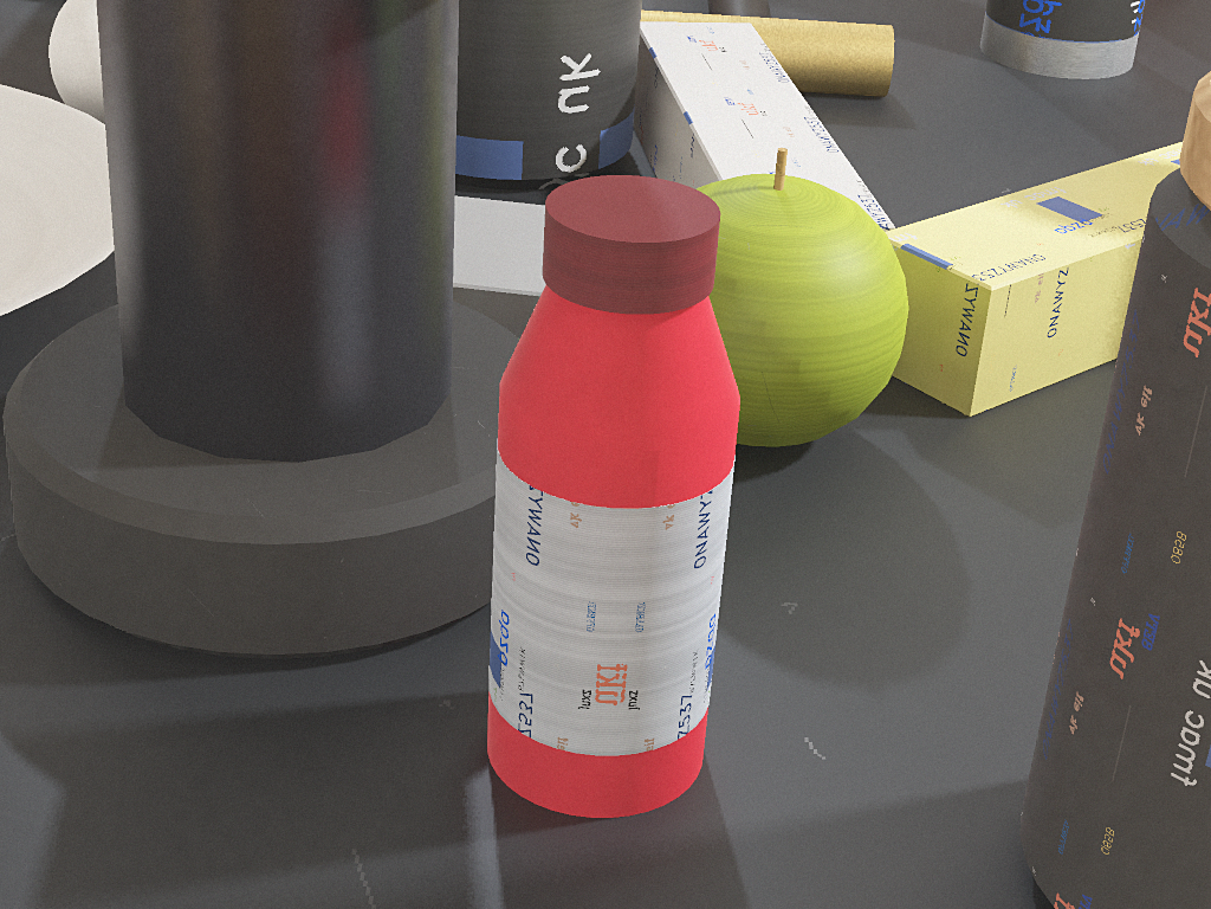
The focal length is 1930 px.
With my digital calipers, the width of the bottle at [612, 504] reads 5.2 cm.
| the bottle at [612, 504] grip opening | 5.2 cm |
